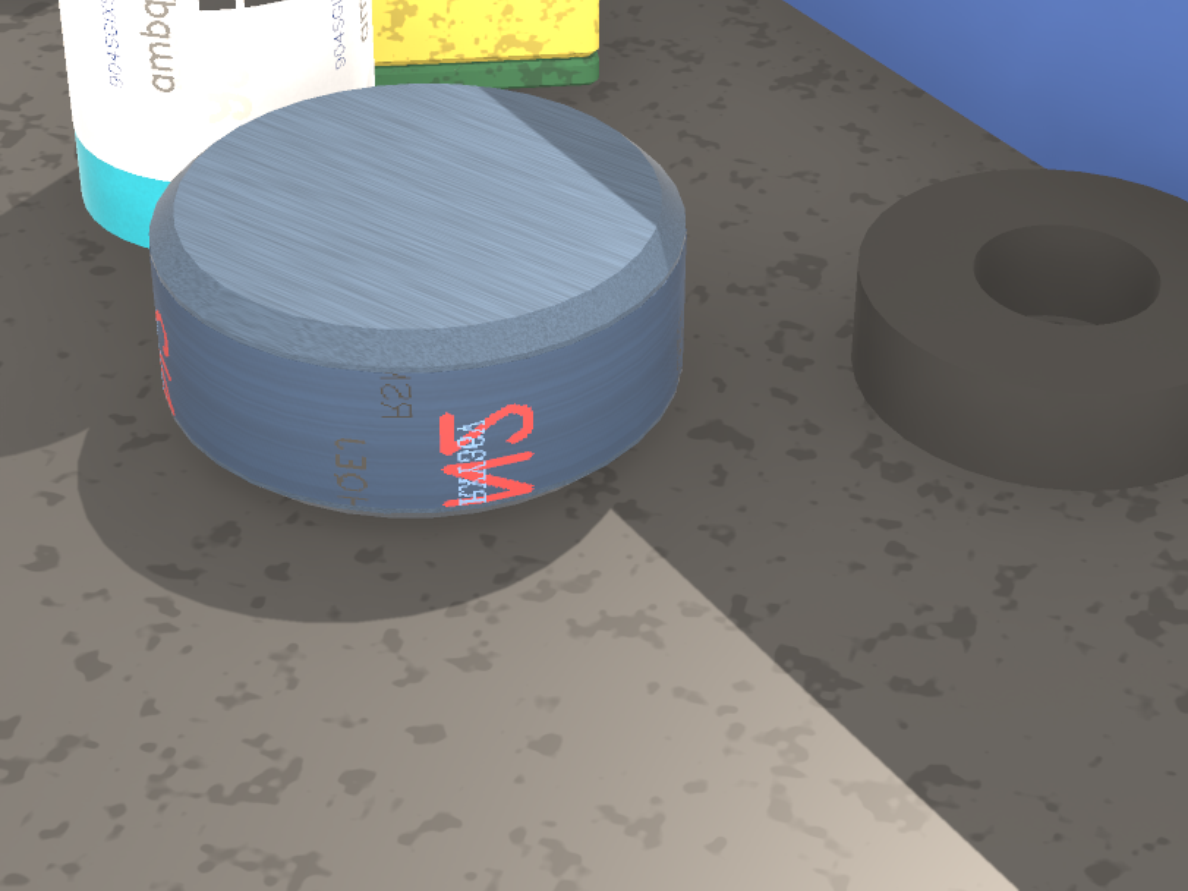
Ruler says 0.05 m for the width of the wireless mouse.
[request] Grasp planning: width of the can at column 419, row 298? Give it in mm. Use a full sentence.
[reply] The span of the can at column 419, row 298 from edge to edge is 81 mm.
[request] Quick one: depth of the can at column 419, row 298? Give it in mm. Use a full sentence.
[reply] In camera coordinates, the can at column 419, row 298 has a depth of 373 mm.
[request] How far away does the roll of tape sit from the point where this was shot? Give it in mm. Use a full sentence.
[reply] The roll of tape sits 395 mm from the camera.
